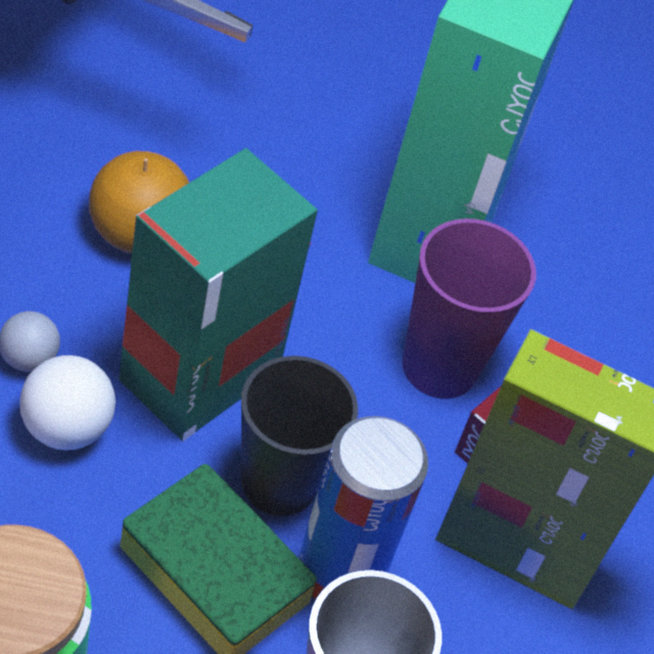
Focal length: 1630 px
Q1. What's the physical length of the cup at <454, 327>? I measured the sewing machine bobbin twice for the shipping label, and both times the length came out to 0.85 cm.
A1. 12 cm

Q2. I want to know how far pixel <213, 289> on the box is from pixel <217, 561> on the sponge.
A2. 16 cm

